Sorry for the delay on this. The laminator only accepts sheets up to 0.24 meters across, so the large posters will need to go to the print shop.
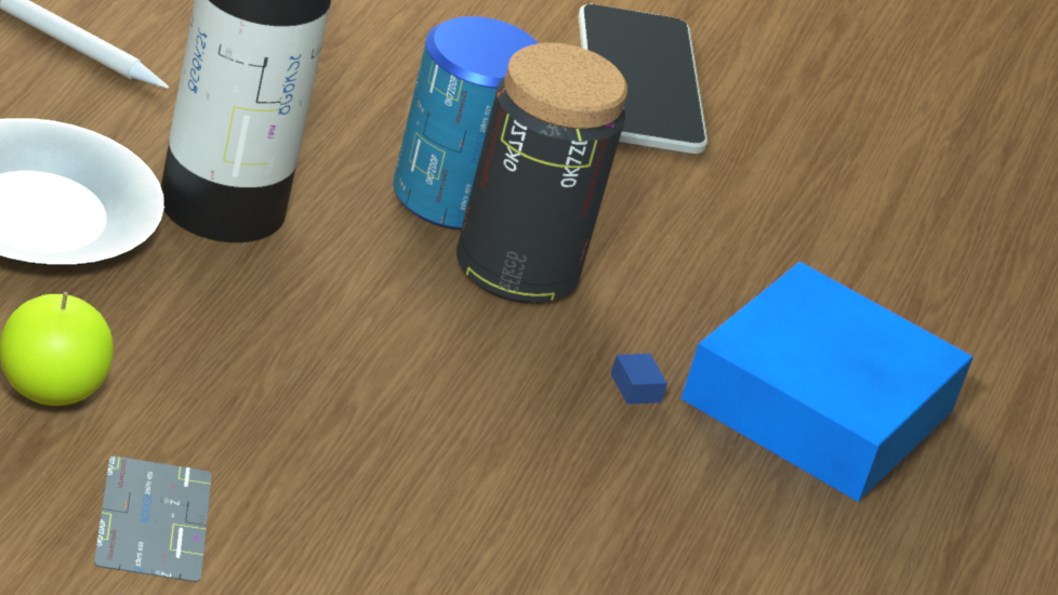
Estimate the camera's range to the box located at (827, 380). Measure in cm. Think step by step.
Real size ≈ 12.9 cm
Edge pixels: (728, 320), (926, 435)
Apparent size = sqrt((926 - 728)^2 + (435 - 320)^2) = 229 px
Focal length ≈ 3000 px
Distance from the camera = focal length * real size / apparent size = 3000 * 12.9 / 229 = 169.0 cm
